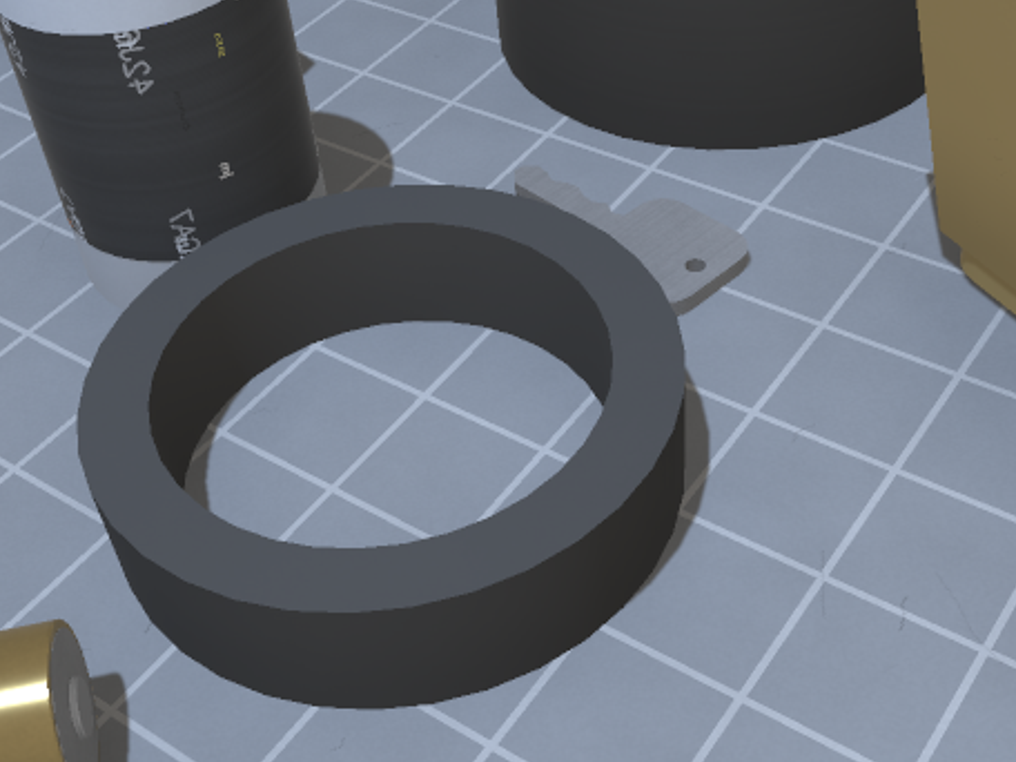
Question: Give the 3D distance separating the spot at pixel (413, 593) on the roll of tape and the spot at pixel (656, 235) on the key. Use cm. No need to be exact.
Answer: around 11 centimeters

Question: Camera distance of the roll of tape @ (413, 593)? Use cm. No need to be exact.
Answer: around 21 centimeters

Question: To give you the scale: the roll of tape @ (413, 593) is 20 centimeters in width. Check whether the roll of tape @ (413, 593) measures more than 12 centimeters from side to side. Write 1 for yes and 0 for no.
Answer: 1

